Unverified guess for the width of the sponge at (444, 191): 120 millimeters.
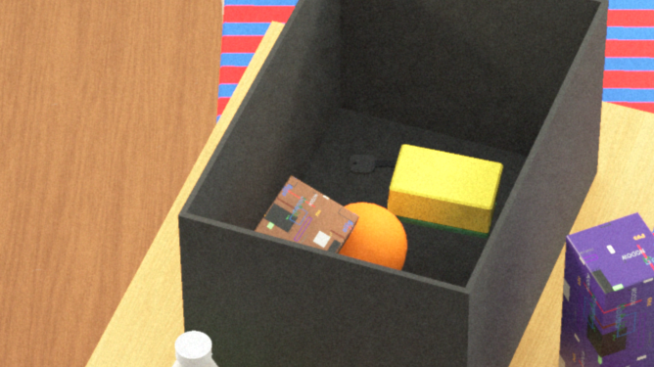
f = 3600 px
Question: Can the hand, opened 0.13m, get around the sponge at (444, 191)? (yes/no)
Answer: yes

